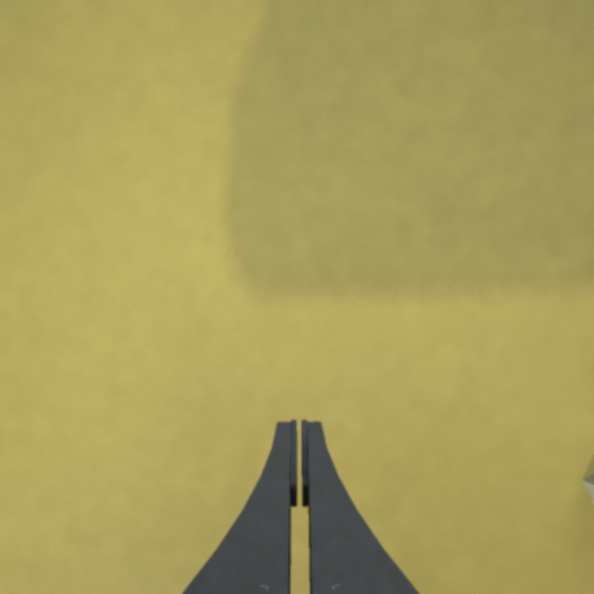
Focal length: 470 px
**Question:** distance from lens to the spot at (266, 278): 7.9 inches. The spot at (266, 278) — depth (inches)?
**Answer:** 7.9 inches.

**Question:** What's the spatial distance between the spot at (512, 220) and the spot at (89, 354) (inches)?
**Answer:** 7.5 inches.

